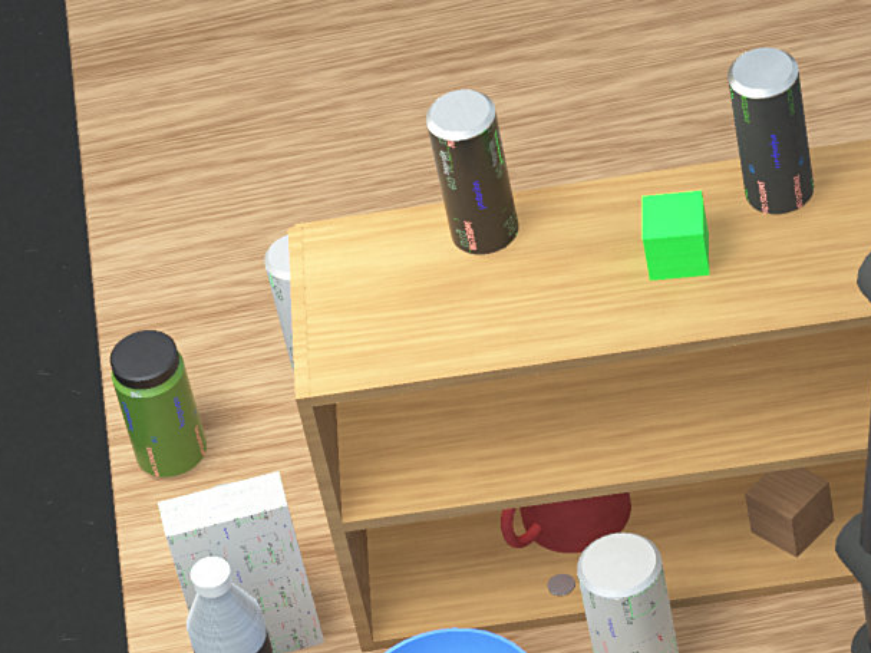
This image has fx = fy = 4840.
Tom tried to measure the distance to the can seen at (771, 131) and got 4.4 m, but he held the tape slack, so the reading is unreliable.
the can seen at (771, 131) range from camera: 3.63 m
